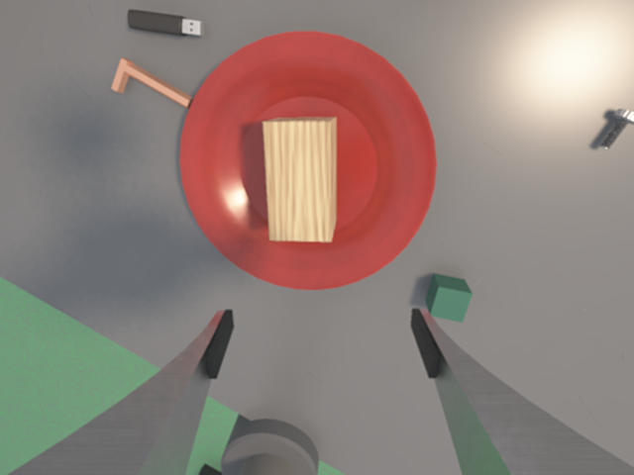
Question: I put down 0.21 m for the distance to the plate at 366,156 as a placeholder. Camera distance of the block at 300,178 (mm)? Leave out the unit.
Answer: 243

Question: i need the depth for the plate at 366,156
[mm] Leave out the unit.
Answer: 284

